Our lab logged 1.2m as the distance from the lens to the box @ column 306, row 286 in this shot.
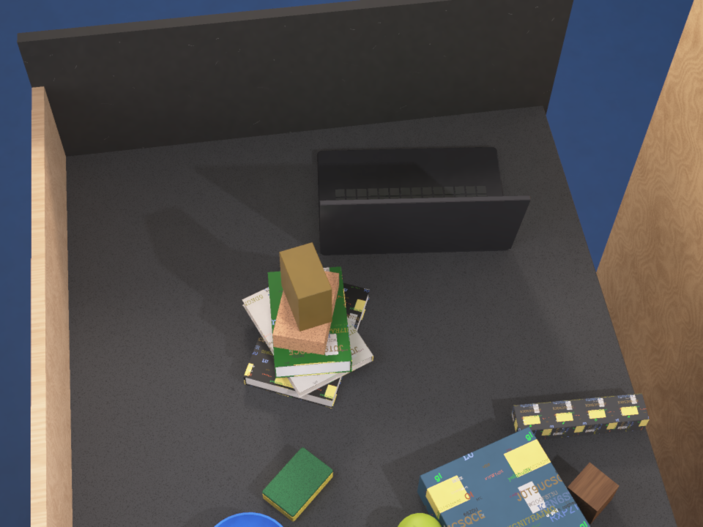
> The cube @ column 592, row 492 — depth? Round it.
1.2m
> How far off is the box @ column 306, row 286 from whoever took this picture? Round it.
1.2m
